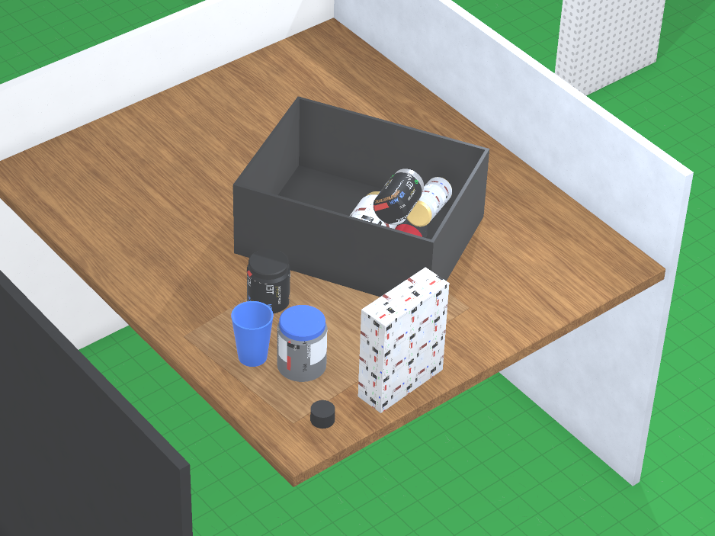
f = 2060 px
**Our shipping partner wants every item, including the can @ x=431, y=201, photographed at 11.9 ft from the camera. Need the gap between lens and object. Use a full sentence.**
The camera sees the can @ x=431, y=201 at a depth of 12.8 ft.

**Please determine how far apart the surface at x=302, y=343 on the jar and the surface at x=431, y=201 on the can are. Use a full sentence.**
The straight-line distance between the surface at x=302, y=343 on the jar and the surface at x=431, y=201 on the can is 1.4 ft.

